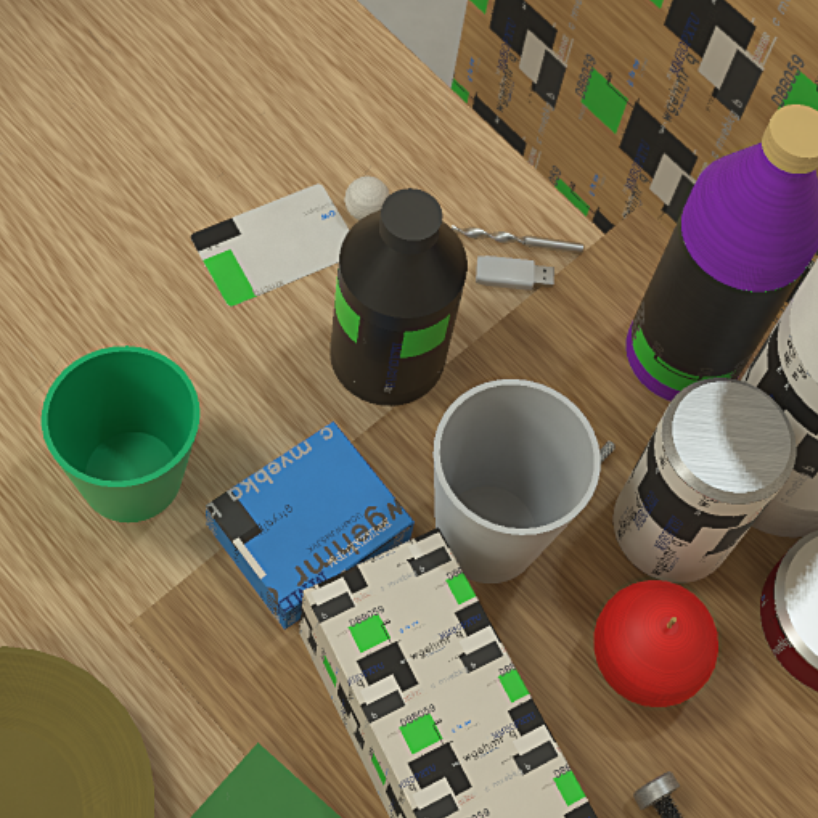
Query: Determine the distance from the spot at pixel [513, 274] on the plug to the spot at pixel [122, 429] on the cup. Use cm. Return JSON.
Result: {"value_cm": 24}
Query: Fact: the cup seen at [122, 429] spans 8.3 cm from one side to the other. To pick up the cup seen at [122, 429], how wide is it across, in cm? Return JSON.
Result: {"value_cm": 8.3}
